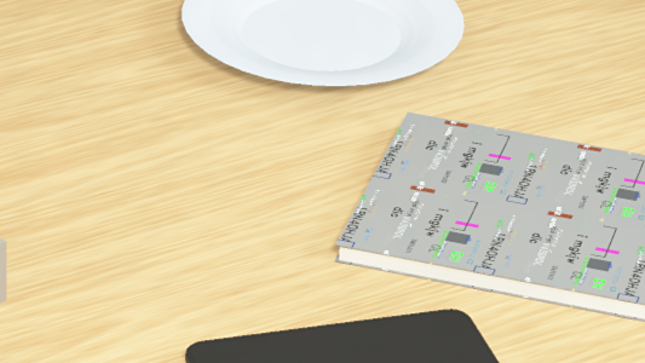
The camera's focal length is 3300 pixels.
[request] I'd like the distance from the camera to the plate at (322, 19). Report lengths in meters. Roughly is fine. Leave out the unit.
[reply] 2
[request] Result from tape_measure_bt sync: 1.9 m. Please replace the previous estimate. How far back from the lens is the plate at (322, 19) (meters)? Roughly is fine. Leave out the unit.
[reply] 1.9
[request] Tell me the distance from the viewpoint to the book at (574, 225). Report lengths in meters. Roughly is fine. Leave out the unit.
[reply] 1.7
